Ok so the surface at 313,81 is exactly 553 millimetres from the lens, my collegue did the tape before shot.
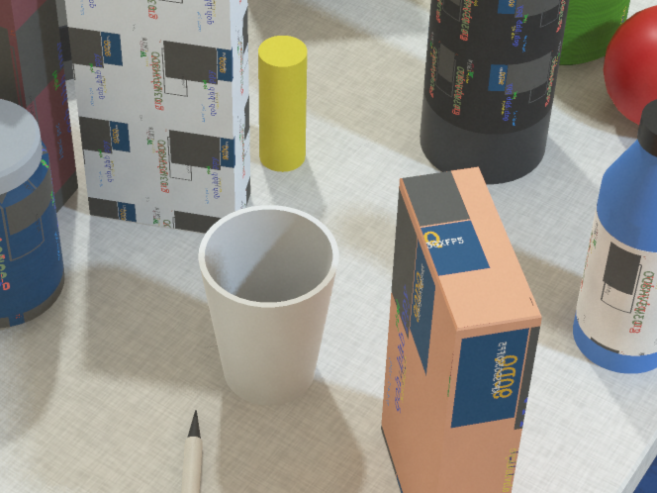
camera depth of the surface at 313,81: 553 millimetres
